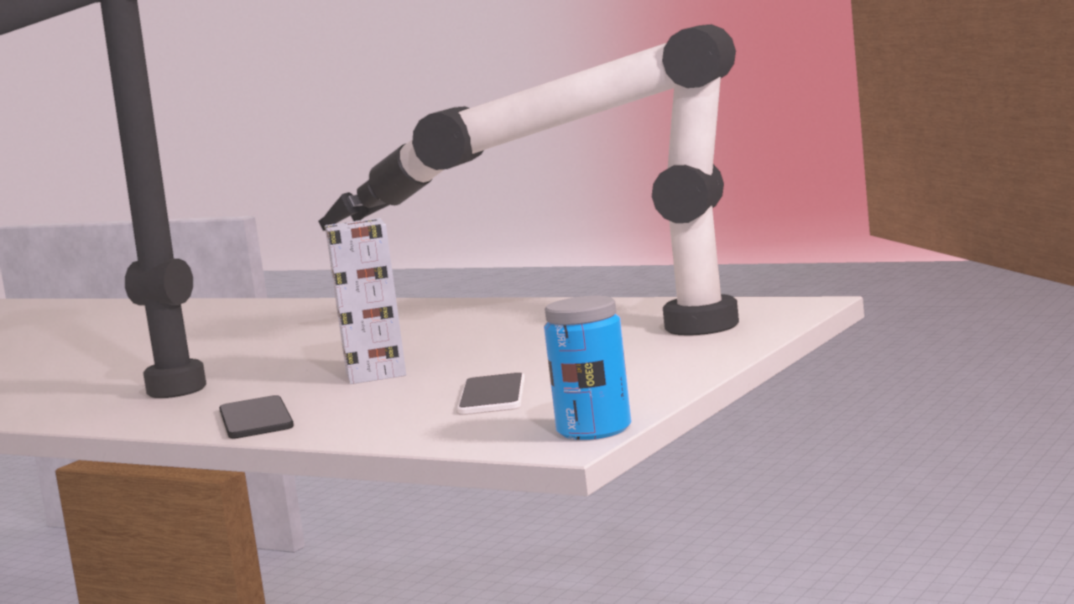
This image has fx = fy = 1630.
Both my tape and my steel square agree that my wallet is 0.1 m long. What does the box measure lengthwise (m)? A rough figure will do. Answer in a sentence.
My estimate is 0.2 m.
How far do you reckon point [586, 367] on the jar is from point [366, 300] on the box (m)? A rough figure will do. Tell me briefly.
0.5 m
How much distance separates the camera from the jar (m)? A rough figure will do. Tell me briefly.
About 1.6 m.
